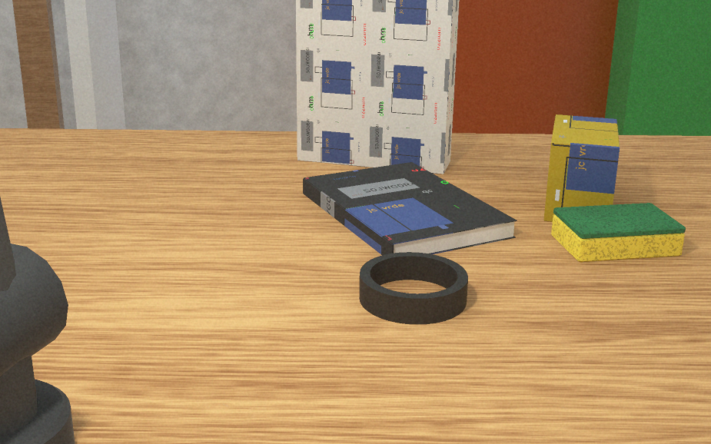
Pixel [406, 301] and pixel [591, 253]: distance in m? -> It comes to 0.226 m.
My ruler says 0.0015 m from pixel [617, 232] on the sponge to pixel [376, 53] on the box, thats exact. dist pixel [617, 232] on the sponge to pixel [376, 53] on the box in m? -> I think there's been a mix-up: it looks like 0.38 m, not 0.0015 m.
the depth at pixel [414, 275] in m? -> About 0.789 m.
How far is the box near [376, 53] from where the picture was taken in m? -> It's about 1.041 m away.
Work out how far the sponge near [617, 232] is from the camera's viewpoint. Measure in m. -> I'd say 0.826 m.
